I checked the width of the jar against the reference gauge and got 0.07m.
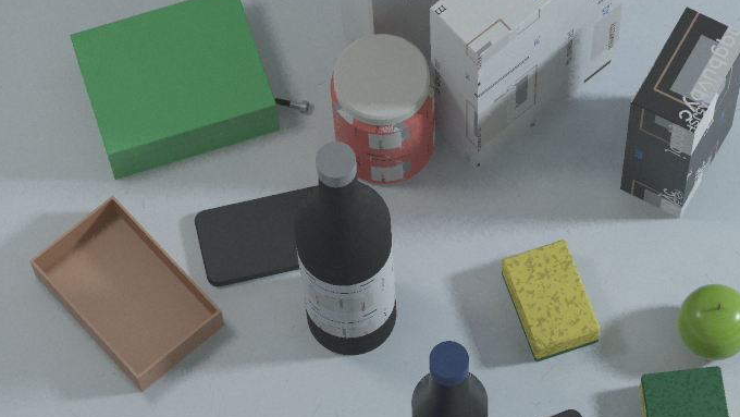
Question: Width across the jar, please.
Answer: 0.07m

